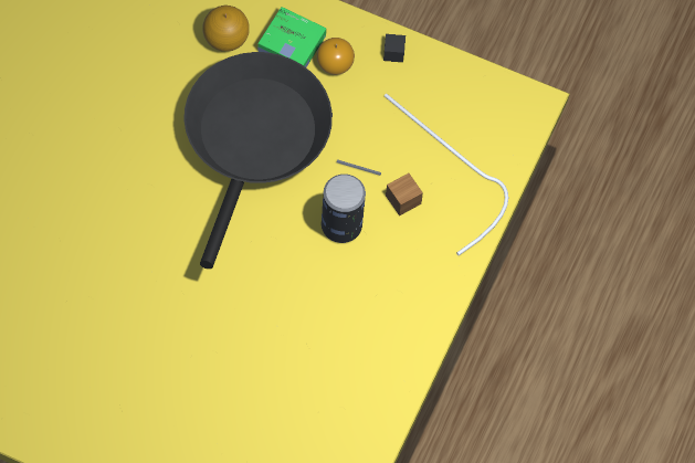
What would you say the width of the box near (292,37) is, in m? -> about 0.09 m
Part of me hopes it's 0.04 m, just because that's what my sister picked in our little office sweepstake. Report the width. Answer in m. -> about 0.09 m
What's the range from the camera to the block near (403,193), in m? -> about 4.27 m
